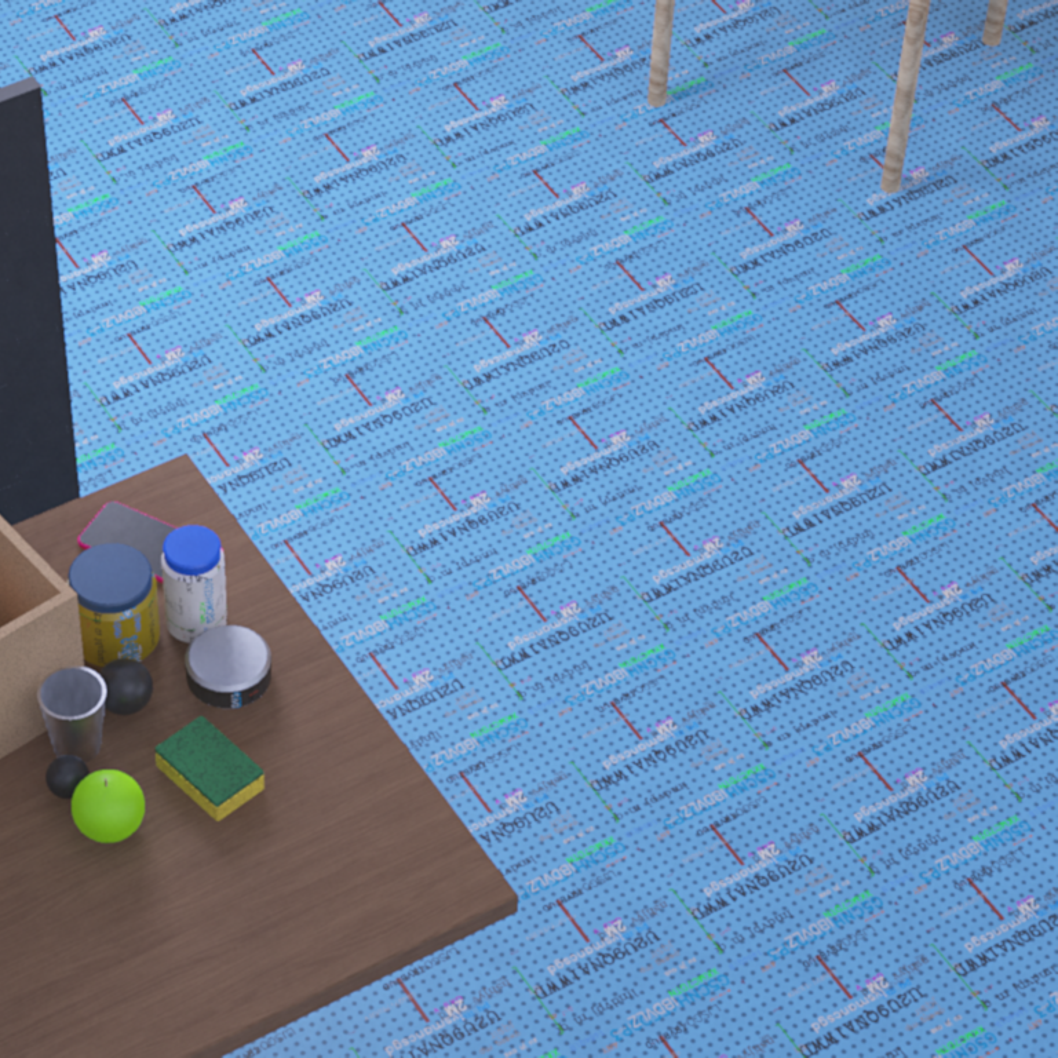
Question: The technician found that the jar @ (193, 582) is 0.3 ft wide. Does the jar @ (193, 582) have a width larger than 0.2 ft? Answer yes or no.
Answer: Yes

